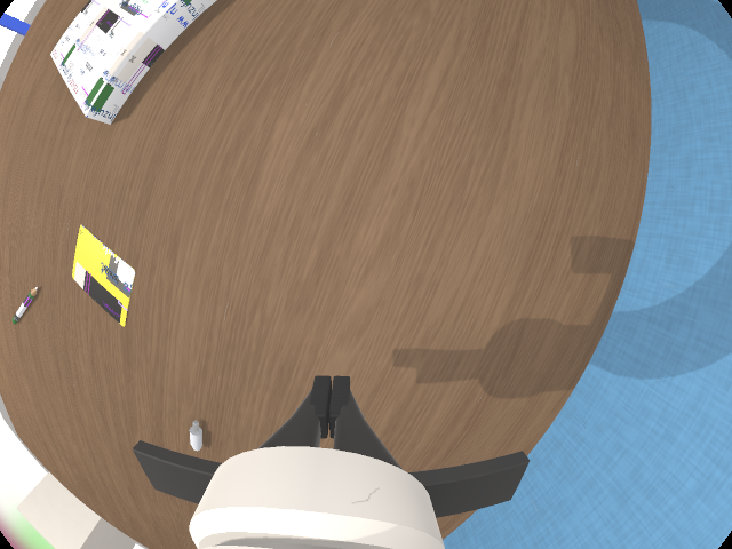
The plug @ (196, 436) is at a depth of 17 cm.
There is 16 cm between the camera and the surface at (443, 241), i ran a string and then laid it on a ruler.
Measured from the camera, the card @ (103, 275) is 15 cm away.
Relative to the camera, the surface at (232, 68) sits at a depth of 13 cm.
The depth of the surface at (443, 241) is 16 cm.
